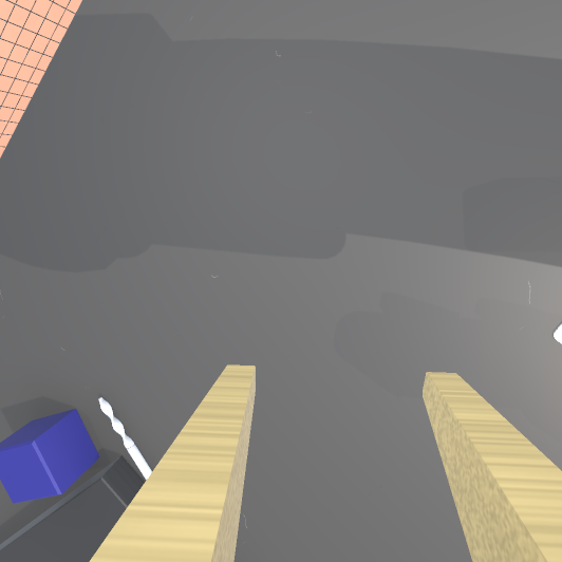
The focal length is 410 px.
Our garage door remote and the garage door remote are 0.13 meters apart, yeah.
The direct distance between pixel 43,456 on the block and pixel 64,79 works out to 0.195 meters.
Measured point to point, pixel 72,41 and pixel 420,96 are 0.163 meters apart.
